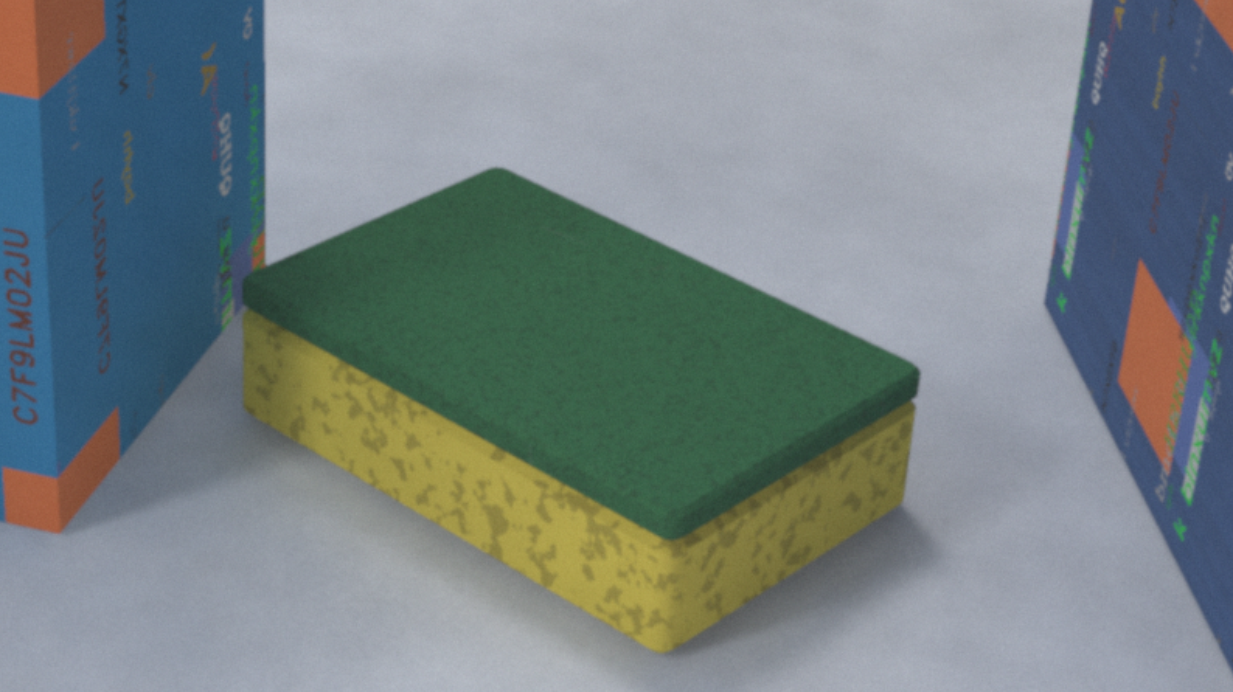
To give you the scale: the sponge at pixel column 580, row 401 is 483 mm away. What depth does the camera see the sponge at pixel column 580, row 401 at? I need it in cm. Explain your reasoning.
Distance from the camera = 48.3 cm (given)
Answer: 48.3 cm
